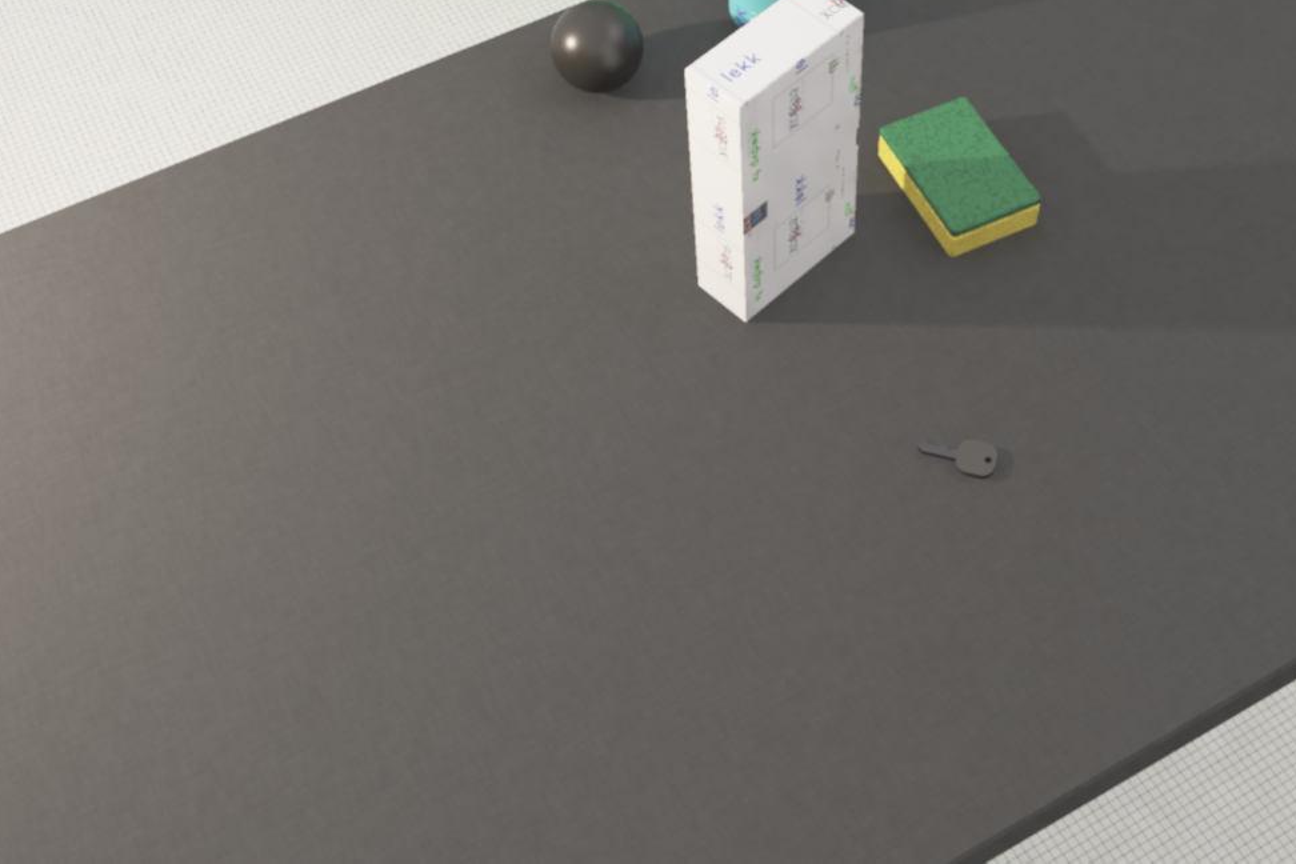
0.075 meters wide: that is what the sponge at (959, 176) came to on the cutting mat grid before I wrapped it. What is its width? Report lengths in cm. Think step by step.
Real size = 7.5 cm (from the question)
Answer: 7.5 cm
